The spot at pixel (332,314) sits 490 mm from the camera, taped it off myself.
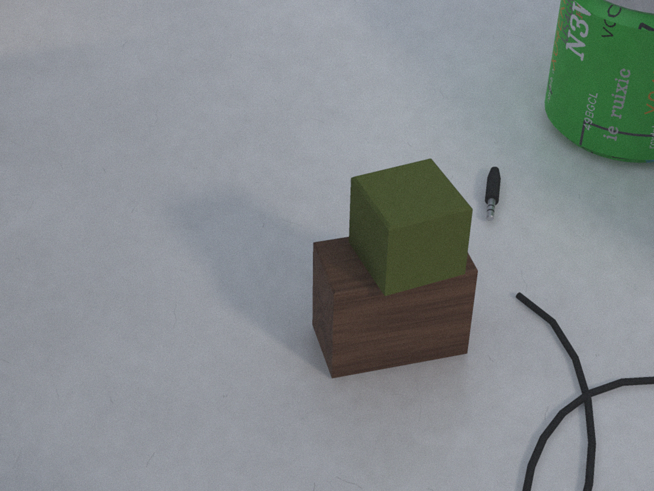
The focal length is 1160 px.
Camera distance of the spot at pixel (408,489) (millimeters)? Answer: 468
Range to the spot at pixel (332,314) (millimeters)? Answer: 490
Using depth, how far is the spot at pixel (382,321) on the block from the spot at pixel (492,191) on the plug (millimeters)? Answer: 141
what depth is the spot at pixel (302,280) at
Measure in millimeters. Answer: 565
